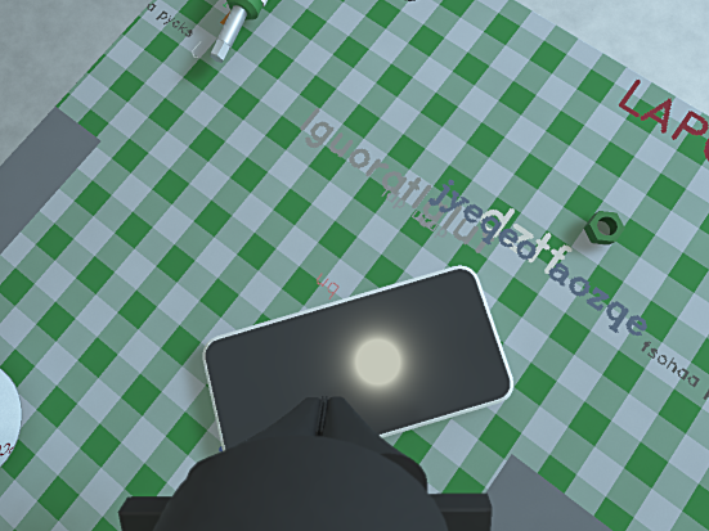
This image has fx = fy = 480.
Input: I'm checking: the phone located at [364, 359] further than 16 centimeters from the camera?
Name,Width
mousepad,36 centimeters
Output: Yep
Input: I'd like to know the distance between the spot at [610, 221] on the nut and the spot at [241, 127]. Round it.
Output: 22 centimeters
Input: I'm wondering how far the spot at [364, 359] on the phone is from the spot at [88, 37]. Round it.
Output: 132 centimeters
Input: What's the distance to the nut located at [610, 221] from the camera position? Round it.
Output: 26 centimeters
